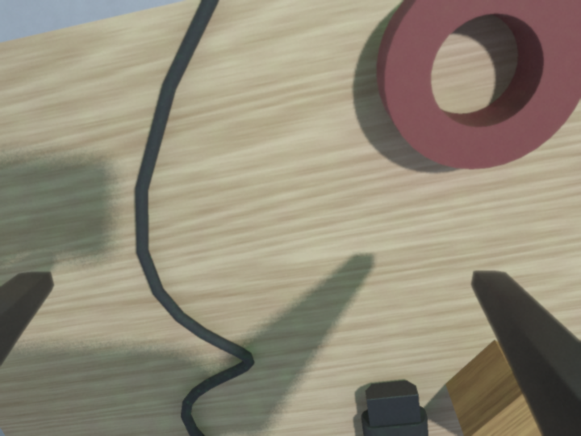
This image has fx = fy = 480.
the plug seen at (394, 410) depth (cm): 20.8
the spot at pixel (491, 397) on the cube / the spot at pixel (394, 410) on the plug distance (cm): 4.1
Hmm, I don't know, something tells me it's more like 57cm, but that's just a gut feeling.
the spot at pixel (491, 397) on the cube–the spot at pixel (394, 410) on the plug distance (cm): 4.1
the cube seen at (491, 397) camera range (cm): 18.8
